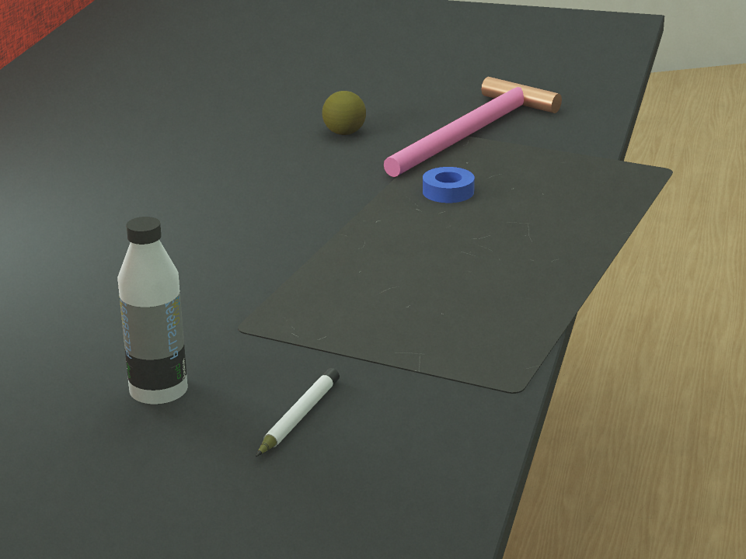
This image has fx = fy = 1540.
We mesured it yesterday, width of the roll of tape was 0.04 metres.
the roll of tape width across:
0.04 metres
